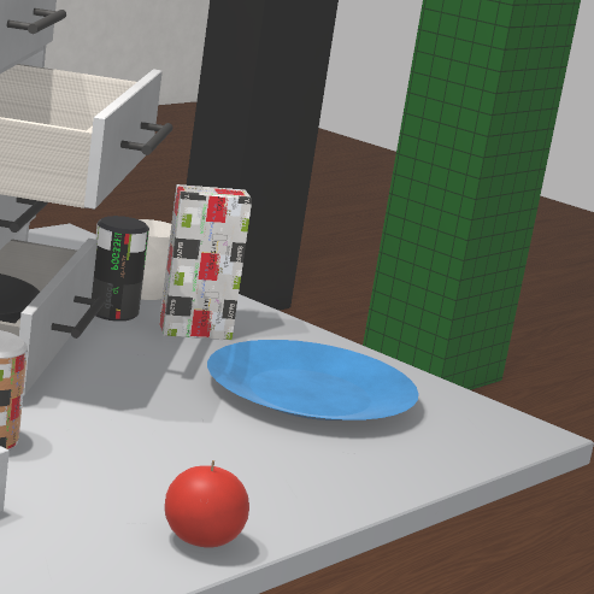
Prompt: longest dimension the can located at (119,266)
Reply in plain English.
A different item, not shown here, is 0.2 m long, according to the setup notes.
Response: The overall length of the can located at (119,266) works out to 0.13 m.

